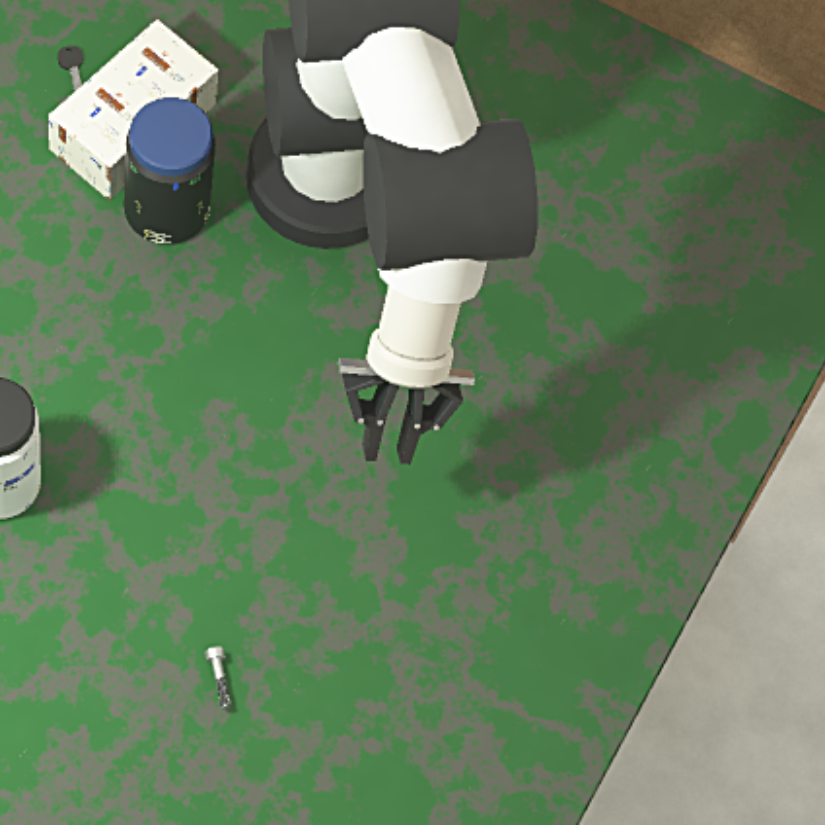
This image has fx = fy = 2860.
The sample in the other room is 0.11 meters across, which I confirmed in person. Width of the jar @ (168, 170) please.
0.07 meters
